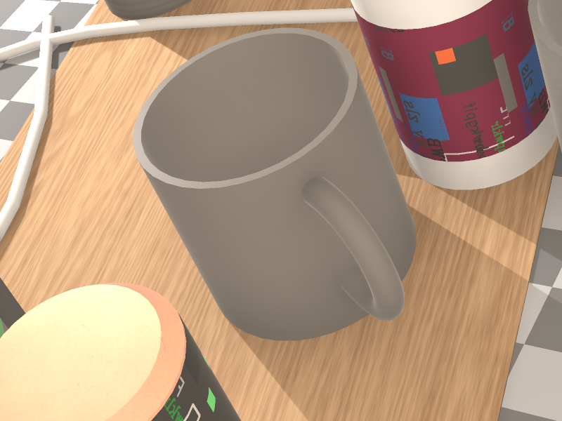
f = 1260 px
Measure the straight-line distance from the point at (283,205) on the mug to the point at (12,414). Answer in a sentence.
The straight-line distance between the point at (283,205) on the mug and the point at (12,414) is 15 cm.
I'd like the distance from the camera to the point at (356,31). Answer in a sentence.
Seen from the camera, the point at (356,31) lies at a depth of 57 cm.
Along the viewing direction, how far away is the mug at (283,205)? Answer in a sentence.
Relative to the camera, the mug at (283,205) sits at a depth of 40 cm.
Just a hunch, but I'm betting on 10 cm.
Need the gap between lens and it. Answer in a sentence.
The z-distance from the camera to the mug at (283,205) is 40 cm.
